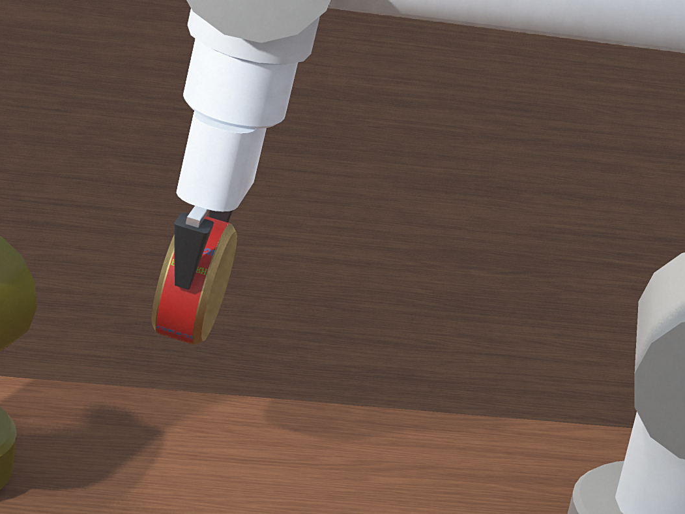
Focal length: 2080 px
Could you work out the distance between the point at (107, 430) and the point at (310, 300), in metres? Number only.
2.29
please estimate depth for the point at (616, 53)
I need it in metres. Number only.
5.41
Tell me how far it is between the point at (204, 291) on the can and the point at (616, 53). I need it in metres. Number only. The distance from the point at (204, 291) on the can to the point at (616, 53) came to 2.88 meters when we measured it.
2.88
